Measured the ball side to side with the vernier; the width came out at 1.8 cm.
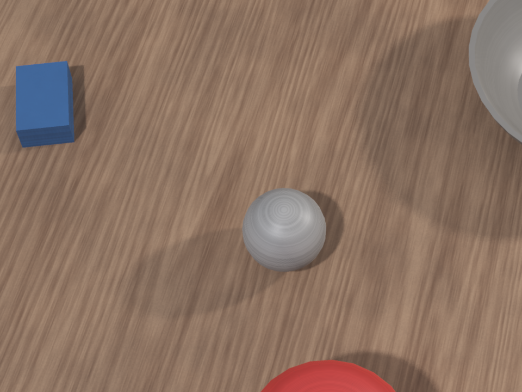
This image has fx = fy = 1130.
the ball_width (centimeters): 1.8
